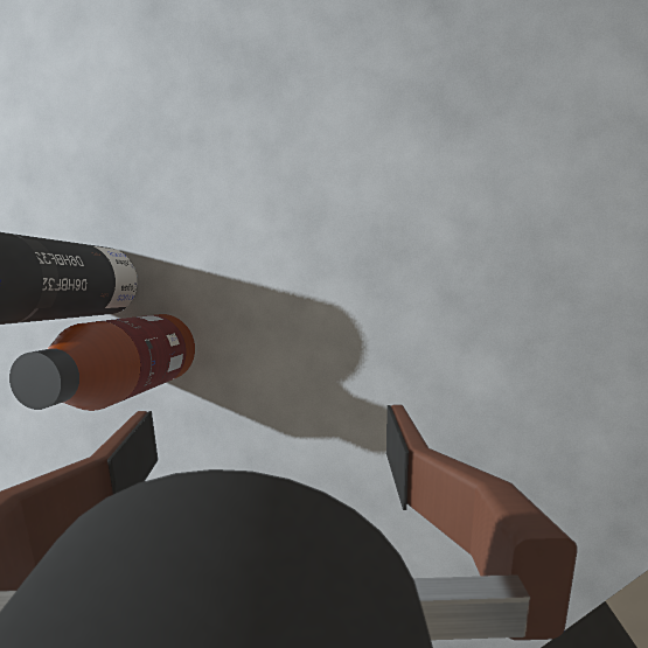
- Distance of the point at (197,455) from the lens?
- ~34 cm.
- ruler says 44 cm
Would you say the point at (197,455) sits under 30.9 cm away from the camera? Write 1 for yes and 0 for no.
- 0
